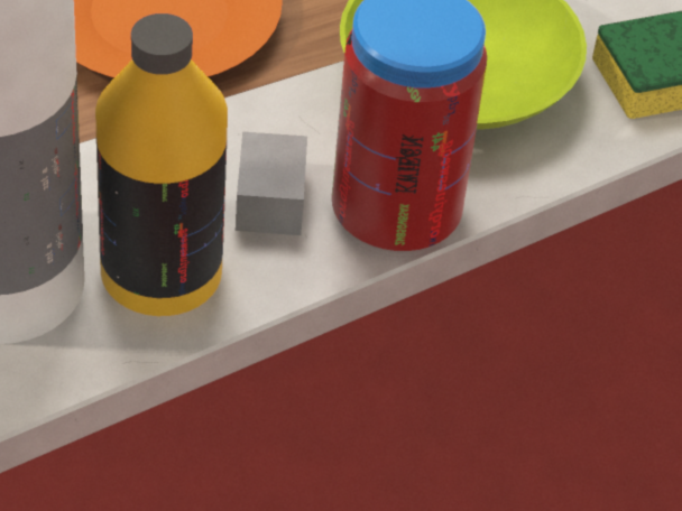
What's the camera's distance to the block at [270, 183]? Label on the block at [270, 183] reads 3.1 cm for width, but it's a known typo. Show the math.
Physical span ≈ 3.6 cm
Edges: (238, 181), (304, 185)
Apparent span = √((304 − 238)² + (185 − 181)²) = 66 px
Focal length ≈ 1970 px
Depth = focal length × physical span ÷ apparent span = 1970 × 3.6 ÷ 66 = 107.5 cm
